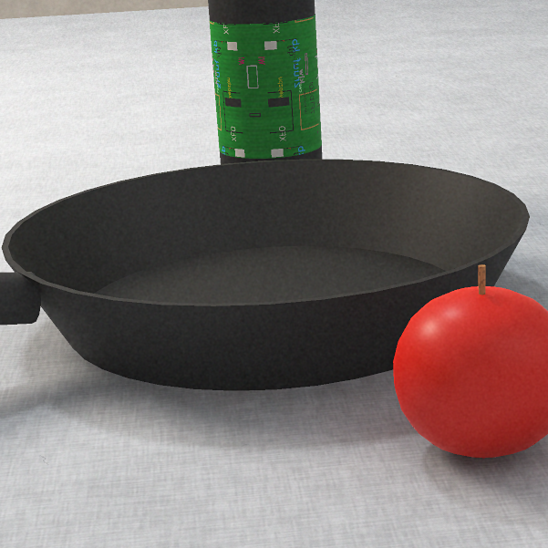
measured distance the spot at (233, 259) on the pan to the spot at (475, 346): 27.8 cm.
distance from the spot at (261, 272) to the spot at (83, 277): 8.9 cm.
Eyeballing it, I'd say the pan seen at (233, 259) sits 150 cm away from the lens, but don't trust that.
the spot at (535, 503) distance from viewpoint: 43.8 cm.
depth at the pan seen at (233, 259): 70.5 cm.
